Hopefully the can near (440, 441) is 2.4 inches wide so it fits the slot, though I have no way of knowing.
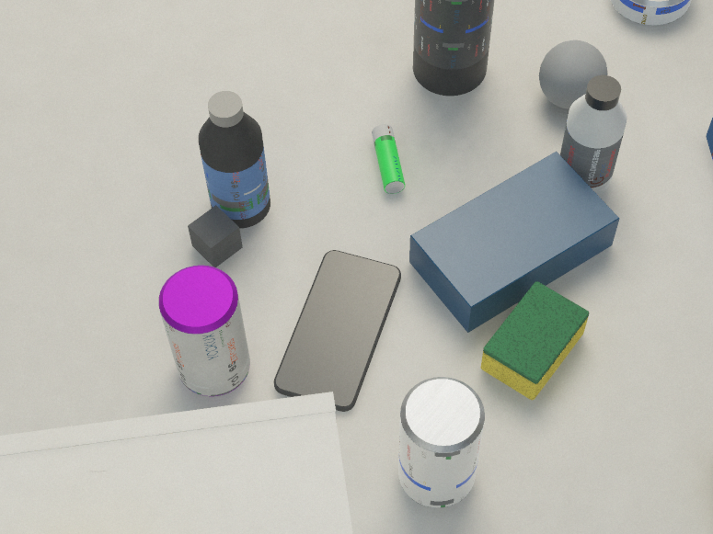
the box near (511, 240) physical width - 3.9 inches
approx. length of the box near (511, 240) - 6.9 inches
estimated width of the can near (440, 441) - 2.5 inches
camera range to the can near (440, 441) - 39.3 inches
